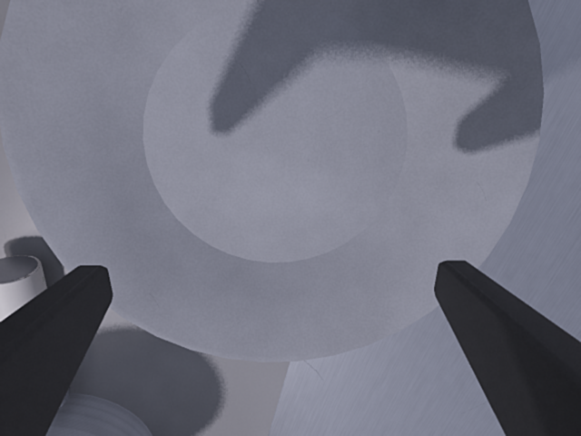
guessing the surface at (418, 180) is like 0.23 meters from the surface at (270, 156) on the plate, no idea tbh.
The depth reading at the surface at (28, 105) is 0.12 meters.
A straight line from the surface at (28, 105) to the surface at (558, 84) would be 0.18 meters long.
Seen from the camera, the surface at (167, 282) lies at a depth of 0.15 meters.
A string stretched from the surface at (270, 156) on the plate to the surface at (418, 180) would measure 0.05 meters.
